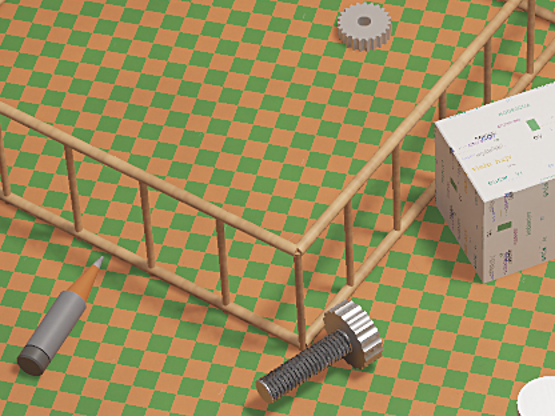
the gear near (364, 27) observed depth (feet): 7
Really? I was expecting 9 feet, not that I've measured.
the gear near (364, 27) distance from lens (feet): 7
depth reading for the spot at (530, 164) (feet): 6
